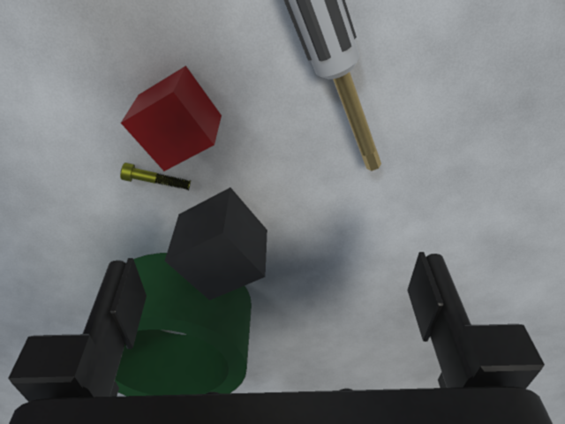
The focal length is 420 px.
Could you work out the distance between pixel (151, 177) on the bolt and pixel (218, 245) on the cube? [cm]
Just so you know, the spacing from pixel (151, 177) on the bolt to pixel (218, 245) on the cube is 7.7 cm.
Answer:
7.7 cm.
